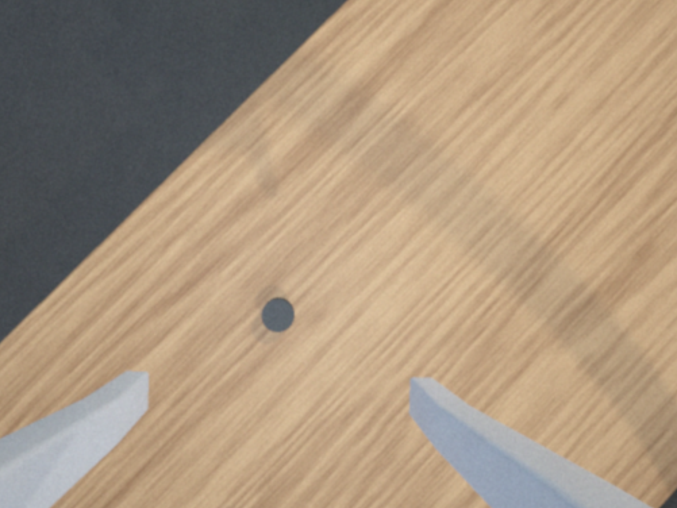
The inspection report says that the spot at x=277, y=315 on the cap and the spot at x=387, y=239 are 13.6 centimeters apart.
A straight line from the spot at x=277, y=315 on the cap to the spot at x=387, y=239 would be 13.6 centimeters long.
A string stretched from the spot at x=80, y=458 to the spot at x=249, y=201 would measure 35.6 centimeters.
